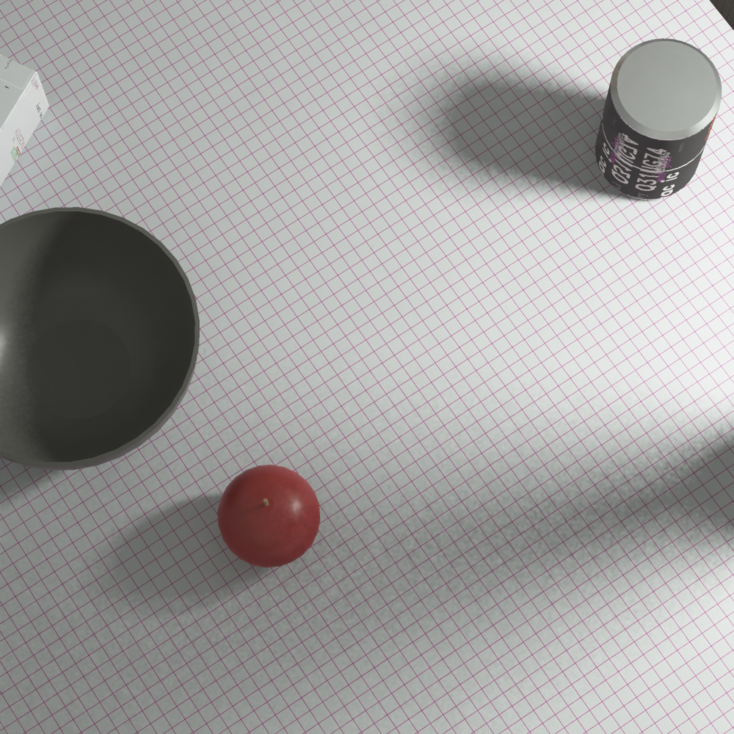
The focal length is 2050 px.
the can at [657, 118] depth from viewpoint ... 1.35m
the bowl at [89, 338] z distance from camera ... 1.42m
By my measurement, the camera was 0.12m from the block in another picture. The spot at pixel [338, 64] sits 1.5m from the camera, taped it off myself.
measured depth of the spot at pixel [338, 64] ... 1.5m
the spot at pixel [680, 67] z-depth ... 1.37m
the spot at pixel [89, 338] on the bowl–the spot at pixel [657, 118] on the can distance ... 0.42m
